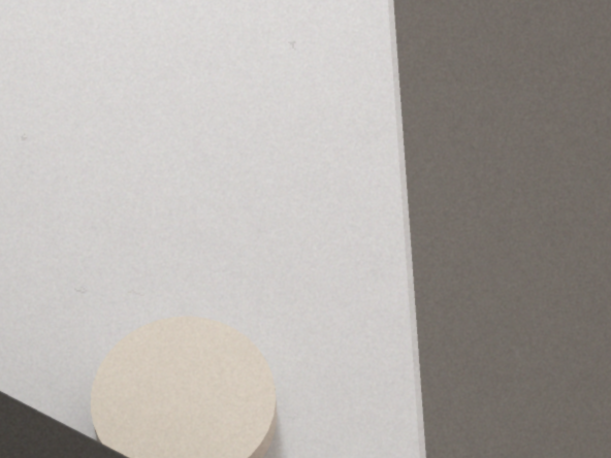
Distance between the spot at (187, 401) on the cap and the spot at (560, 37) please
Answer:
Measured point to point, the spot at (187, 401) on the cap and the spot at (560, 37) are 110 centimeters apart.
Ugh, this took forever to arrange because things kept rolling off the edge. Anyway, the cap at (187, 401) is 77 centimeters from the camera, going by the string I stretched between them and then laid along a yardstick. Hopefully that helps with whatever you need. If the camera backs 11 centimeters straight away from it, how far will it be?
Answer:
Going by the figure you gave, it's 88 centimeters.
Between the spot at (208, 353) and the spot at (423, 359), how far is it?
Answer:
A straight line from the spot at (423, 359) to the spot at (208, 353) would be 94 centimeters long.
